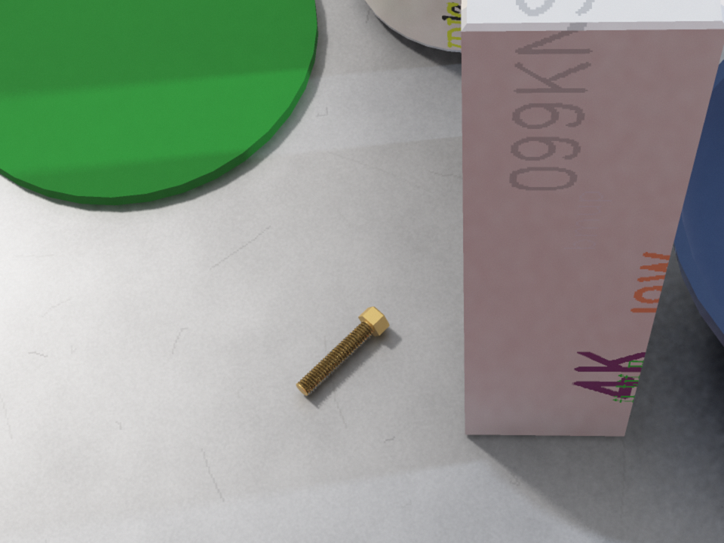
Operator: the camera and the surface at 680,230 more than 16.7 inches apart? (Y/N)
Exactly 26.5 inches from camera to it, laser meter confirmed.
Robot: Y
